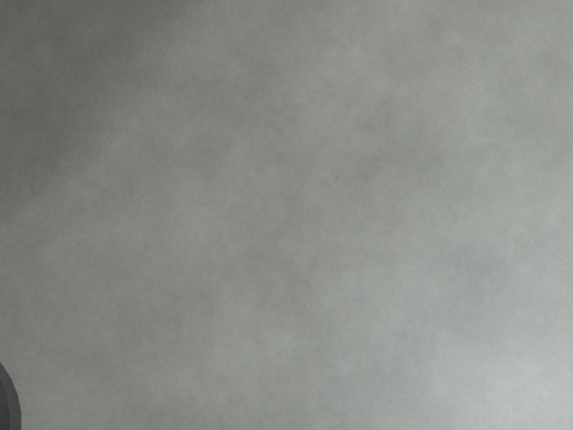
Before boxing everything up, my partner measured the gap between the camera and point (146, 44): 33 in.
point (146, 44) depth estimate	33 in
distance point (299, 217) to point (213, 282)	2.8 in
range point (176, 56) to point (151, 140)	2.3 in
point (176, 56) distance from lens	33 in
